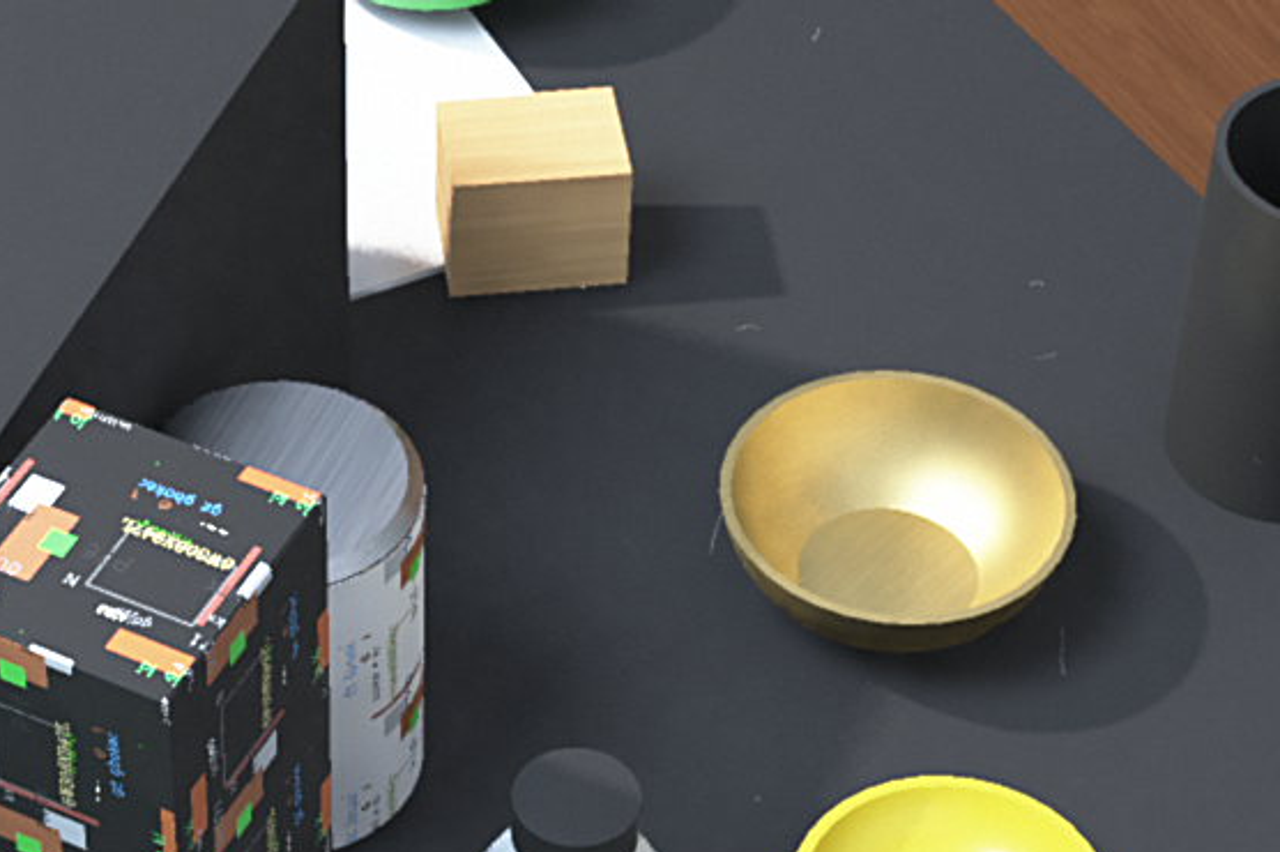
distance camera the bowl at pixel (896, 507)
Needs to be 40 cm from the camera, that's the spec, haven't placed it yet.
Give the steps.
Physical size: about 9.6 cm
Opposite edges: (724, 511), (1073, 511)
Size in pixels = 1073 - 724 = 349 px
Focal length: about 4260 px
Distance = focal length * physical size / size in pixels = 4260 * 9.6 / 349 = 117.2 cm
